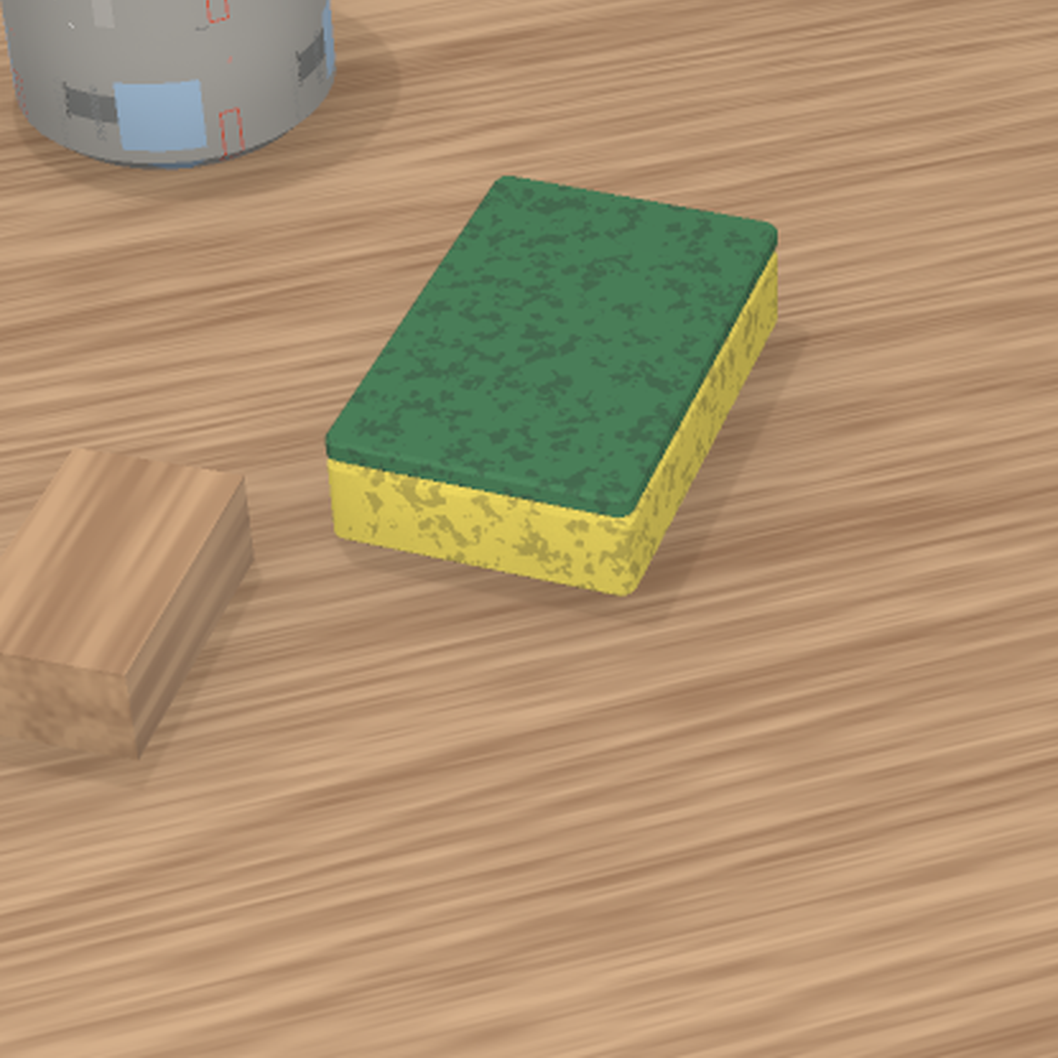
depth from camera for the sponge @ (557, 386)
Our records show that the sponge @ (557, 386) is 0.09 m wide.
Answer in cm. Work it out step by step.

Real size ≈ 9.0 cm (as stated)
Edges: (414, 305), (702, 457)
Size in pixels = √((702 − 414)² + (457 − 305)²) = 326 px
Focal length ≈ 3500 px
Distance = focal length × real size ÷ size in pixels = 3500 × 9.0 ÷ 326 = 96.6 cm
